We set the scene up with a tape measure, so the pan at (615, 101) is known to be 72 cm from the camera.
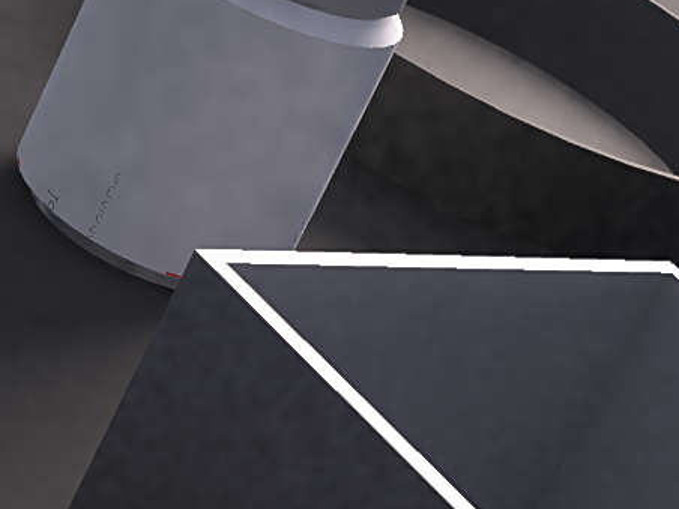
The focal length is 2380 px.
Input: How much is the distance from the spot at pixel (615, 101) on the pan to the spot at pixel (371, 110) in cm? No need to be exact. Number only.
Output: 16
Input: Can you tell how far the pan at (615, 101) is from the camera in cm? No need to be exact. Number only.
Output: 72
